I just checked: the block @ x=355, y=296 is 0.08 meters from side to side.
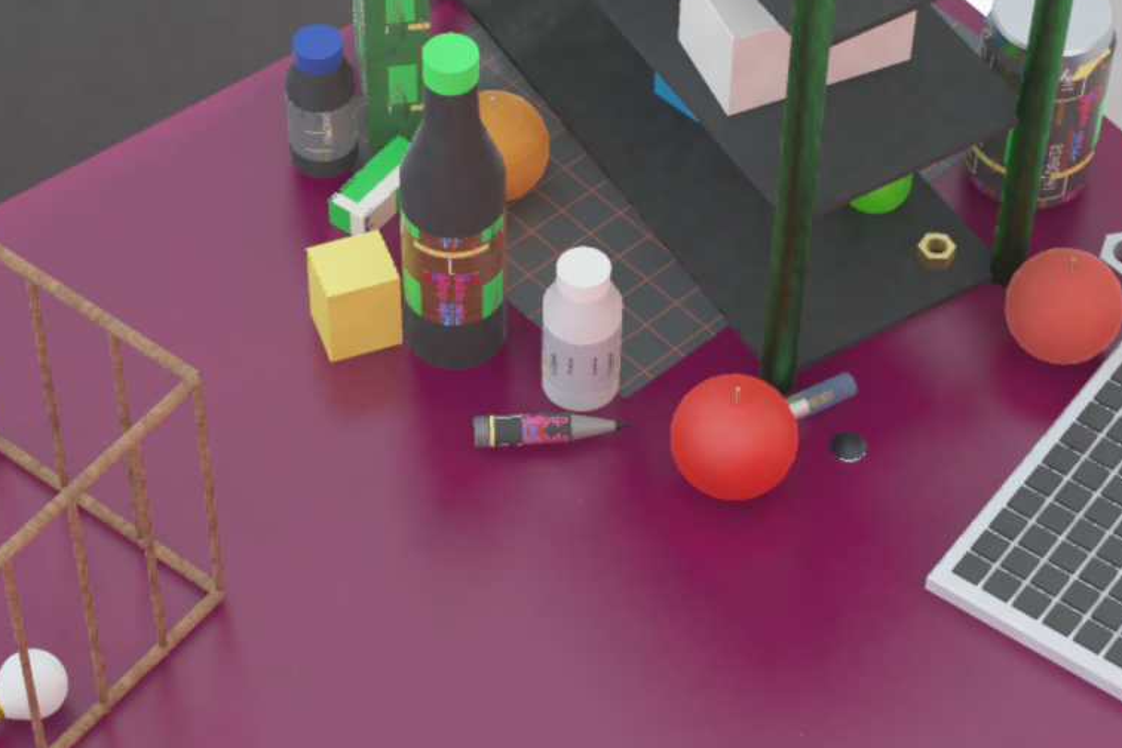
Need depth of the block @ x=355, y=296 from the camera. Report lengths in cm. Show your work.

Physical size ≈ 8.0 cm (as stated)
Edge pixels: (310, 307), (399, 284)
Size in the image = sqrt((399 - 310)^2 + (307 - 284)^2) = 92 px
Focal length ≈ 3310 px
Distance = focal length * physical size / size in the image = 3310 * 8.0 / 92 = 287.8 cm
